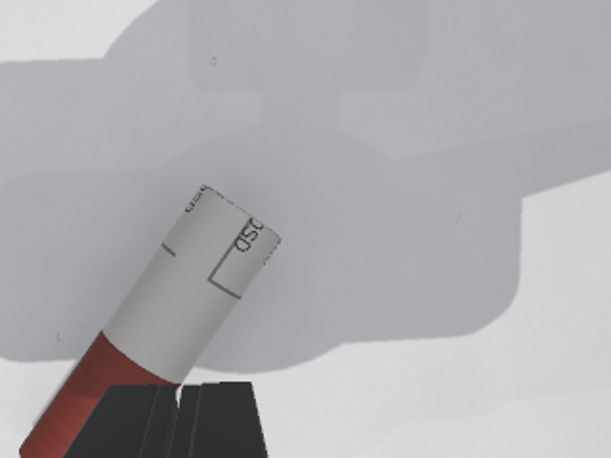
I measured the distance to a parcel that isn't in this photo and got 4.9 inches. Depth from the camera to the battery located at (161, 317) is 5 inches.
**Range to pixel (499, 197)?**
around 6 inches

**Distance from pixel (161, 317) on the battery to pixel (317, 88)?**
around 2 inches

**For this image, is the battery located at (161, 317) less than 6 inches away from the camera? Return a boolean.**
true

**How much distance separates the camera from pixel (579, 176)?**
around 6 inches

